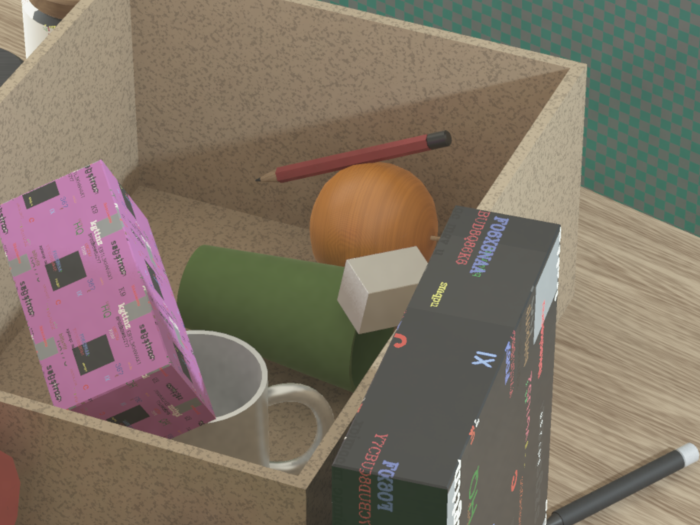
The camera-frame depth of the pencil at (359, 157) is 6 feet.
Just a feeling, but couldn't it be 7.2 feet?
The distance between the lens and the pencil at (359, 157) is 6 feet.
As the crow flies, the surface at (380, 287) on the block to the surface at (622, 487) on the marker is 0.6 feet.
